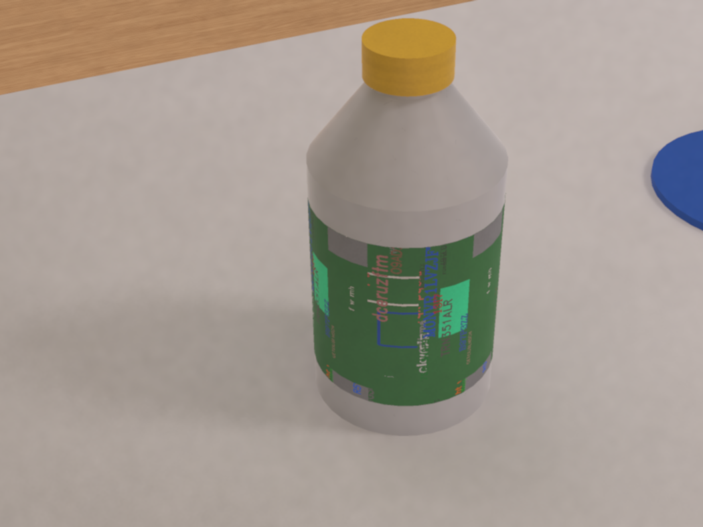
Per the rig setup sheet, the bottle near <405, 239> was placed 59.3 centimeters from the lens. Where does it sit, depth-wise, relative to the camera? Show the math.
Depth ≈ 59.3 cm (your figure)
No estimate is needed, so the answer is 59.3 cm.
